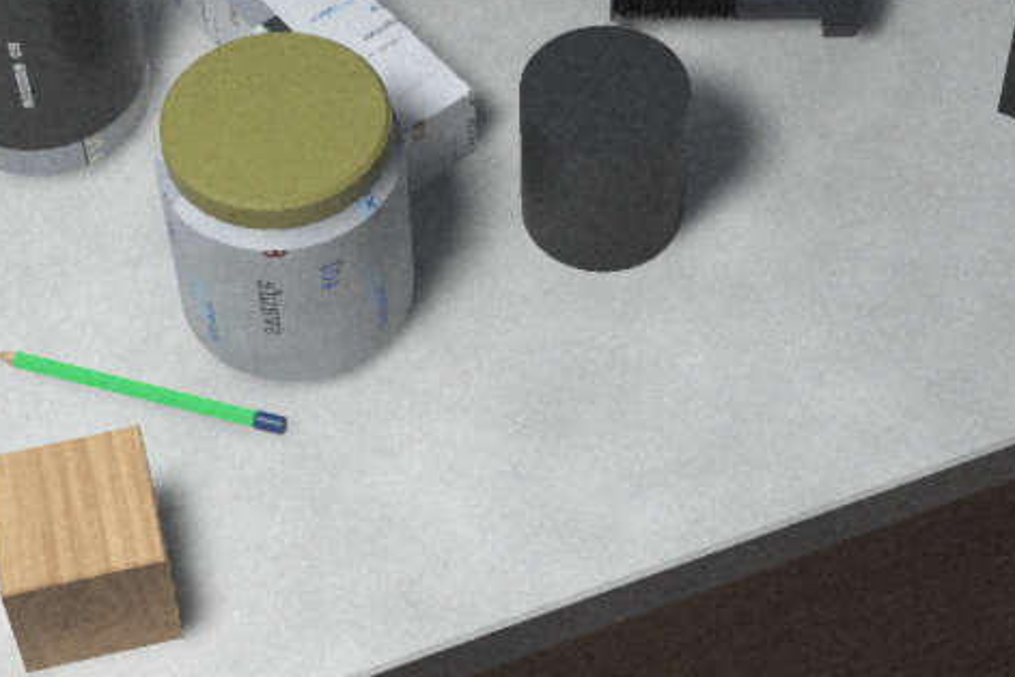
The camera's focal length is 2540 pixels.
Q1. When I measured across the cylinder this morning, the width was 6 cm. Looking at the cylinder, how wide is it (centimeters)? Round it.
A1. 6 cm.

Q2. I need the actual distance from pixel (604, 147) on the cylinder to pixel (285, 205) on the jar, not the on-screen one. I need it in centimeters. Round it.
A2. ~12 cm.

